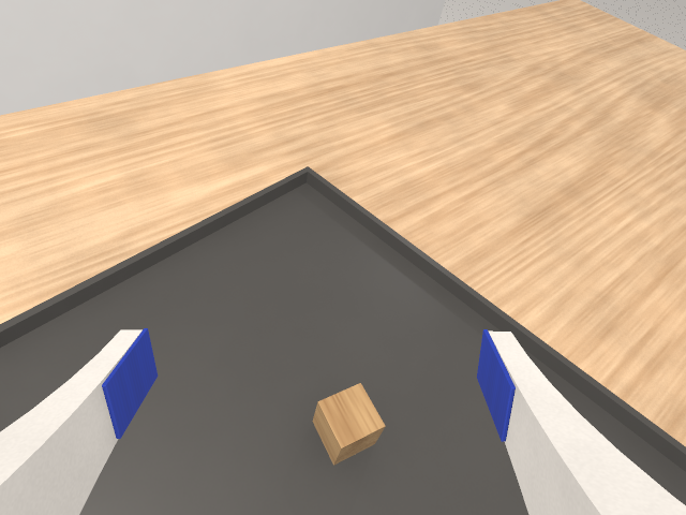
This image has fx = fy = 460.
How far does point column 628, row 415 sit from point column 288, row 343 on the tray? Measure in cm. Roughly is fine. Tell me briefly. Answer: 16 cm or so.
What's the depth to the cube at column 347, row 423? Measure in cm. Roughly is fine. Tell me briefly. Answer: It's roughly 17 cm from the lens.
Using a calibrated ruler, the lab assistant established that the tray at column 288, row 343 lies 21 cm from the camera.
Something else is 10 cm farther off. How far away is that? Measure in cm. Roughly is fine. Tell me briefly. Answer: That comes to 31 cm.
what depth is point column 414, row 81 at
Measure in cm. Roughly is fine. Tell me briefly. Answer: Depth: 40 cm.
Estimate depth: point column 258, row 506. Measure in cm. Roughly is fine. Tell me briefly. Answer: The camera is 16 cm from point column 258, row 506.
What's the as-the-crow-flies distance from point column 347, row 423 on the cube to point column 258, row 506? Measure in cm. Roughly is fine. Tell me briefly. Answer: I get 4 cm.
